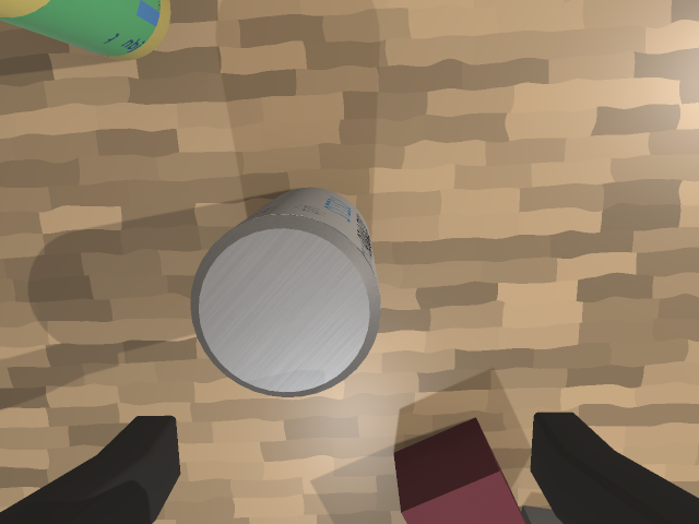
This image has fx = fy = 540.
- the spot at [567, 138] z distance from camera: 29 cm.
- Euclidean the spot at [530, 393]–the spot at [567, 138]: 15 cm.
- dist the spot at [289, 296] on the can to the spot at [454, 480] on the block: 16 cm.
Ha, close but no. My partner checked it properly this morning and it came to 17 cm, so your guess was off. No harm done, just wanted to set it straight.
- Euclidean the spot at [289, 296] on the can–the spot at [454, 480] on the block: 17 cm.
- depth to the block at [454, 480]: 30 cm.
